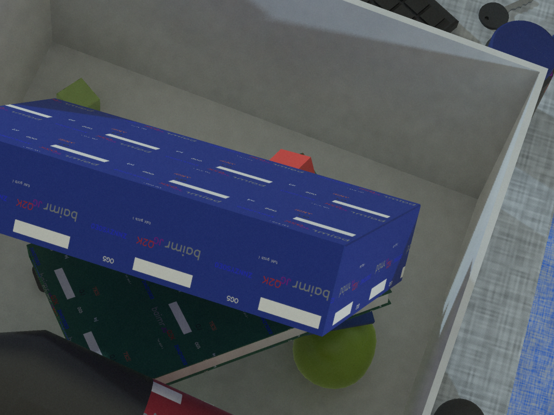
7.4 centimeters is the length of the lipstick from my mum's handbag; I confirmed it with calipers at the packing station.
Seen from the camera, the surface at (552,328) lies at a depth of 206.8 centimeters.
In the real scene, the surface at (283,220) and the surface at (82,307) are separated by 24.2 centimeters, point to point.
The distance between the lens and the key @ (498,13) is 142.4 centimeters.
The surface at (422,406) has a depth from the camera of 105.5 centimeters.
